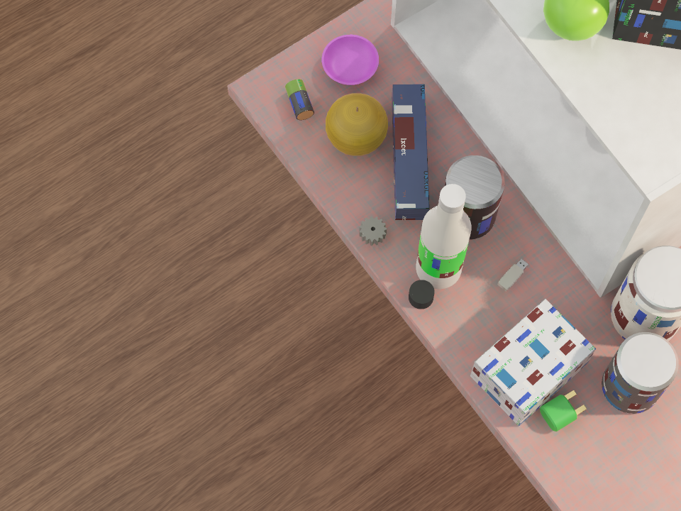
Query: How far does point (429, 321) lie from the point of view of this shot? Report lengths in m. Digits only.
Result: 1.81
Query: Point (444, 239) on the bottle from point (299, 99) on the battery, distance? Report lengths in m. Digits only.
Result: 0.34
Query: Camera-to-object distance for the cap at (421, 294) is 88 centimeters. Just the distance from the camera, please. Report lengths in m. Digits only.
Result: 0.88
